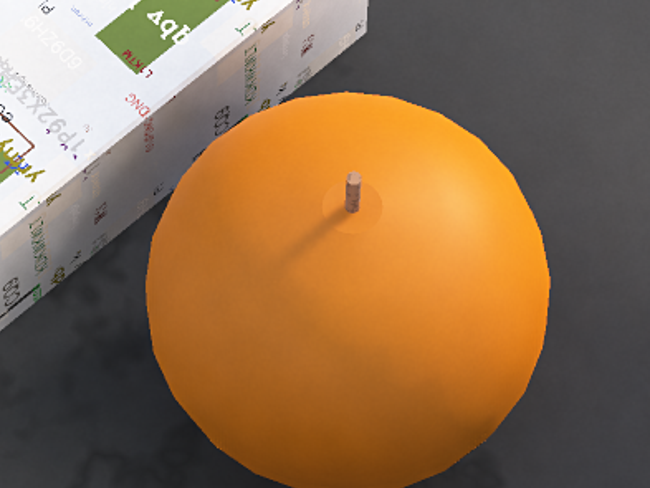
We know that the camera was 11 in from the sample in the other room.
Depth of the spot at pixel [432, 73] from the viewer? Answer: I'd estimate 27 in.
